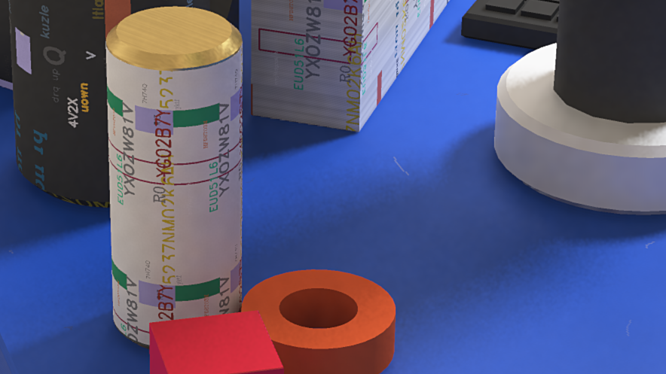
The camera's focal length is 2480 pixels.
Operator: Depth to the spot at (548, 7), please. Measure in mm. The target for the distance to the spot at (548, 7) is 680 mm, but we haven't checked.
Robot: 1276 mm
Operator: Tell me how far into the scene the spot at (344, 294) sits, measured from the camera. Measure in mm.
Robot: 1013 mm
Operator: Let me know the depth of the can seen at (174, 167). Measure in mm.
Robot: 960 mm
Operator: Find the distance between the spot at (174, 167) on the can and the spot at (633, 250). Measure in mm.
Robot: 234 mm
